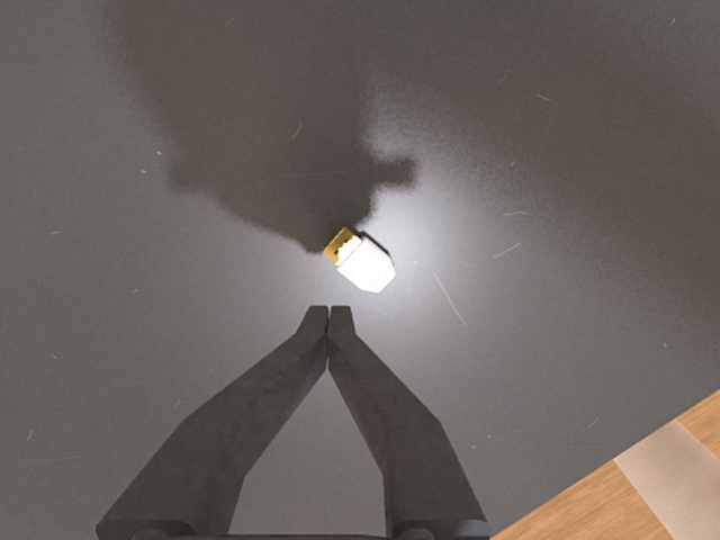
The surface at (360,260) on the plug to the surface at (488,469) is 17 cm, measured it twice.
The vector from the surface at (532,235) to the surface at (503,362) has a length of 8 cm.
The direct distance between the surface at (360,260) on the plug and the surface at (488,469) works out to 17 cm.
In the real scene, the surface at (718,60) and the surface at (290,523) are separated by 35 cm, point to point.
